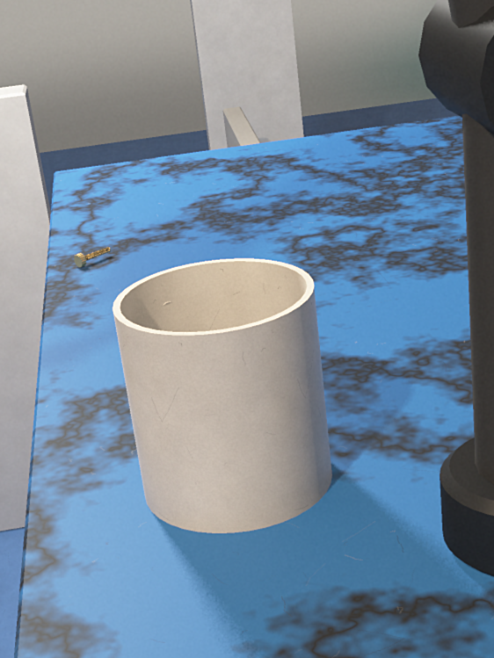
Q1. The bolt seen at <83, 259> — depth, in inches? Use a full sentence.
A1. Measured from the camera, the bolt seen at <83, 259> is 33.7 inches away.

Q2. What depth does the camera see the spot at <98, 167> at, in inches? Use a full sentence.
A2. Relative to the camera, the spot at <98, 167> sits at a depth of 43.8 inches.

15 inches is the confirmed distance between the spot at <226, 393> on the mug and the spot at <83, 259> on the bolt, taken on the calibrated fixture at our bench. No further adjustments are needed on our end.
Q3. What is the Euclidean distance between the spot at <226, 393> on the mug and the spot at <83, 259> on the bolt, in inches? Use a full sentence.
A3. The direct distance between the spot at <226, 393> on the mug and the spot at <83, 259> on the bolt works out to 15 inches.

